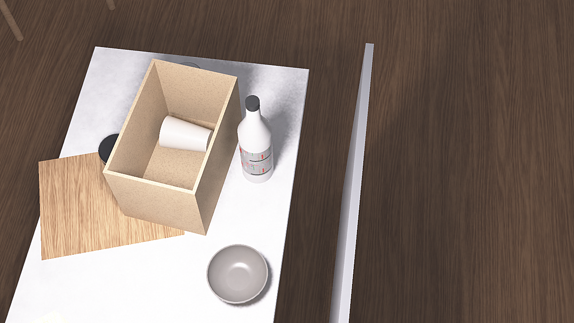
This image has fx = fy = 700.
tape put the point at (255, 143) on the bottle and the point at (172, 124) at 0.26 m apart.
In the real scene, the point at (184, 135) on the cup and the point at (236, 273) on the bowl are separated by 0.35 m, point to point.
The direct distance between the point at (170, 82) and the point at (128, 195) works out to 0.29 m.
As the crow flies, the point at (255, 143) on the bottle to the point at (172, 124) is 0.26 m.
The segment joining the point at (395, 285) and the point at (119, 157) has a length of 1.15 m.
